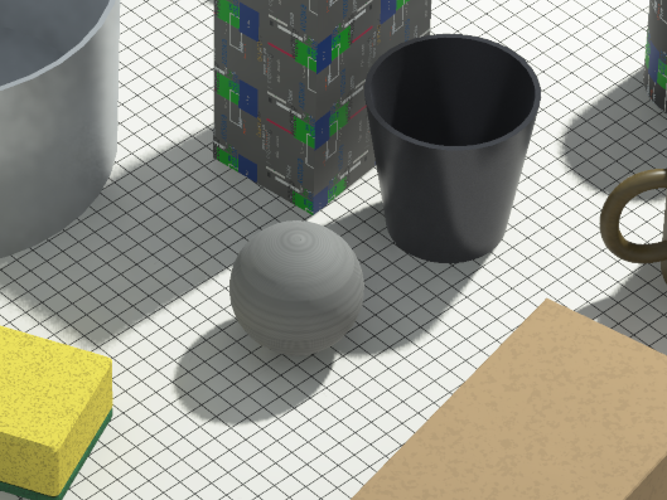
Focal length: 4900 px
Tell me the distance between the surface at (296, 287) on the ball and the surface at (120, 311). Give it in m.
0.11 m.

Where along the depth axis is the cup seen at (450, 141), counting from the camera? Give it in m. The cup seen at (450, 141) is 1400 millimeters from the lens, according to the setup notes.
1.4 m.

